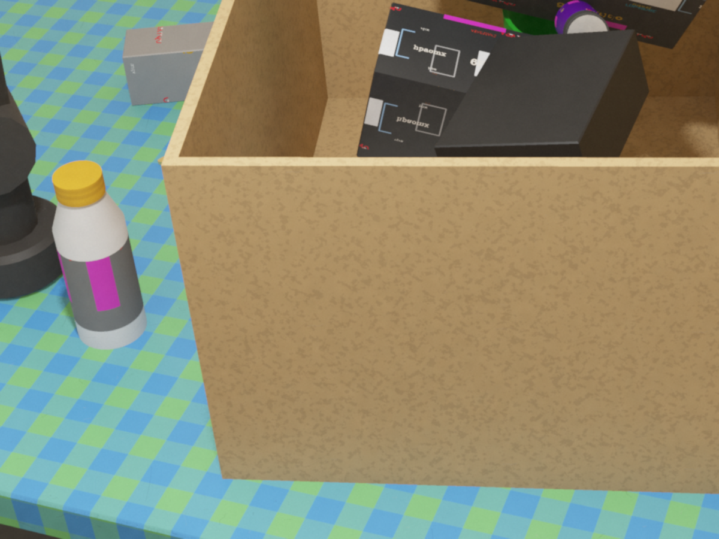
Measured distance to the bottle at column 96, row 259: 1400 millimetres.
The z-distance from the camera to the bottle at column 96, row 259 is 1400 millimetres.
